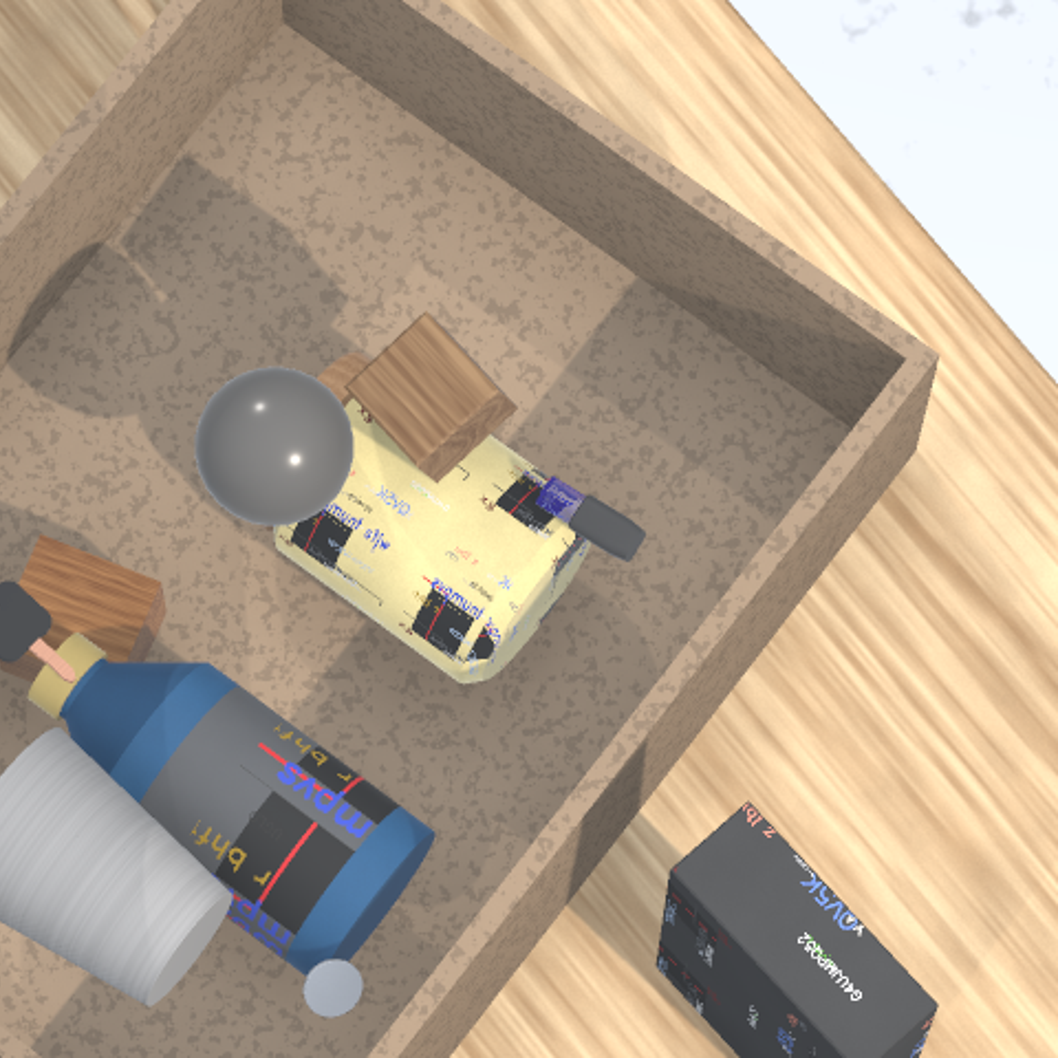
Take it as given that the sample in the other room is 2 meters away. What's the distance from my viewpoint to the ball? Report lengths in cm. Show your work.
Real size: about 5.6 cm
Endpoints: (203, 481), (345, 410)
Apparent size = sqrt((345 - 203)^2 + (481 - 410)^2) = 159 px
Focal length: about 6170 px
Distance = focal length * real size / apparent size = 6170 * 5.6 / 159 = 217.3 cm
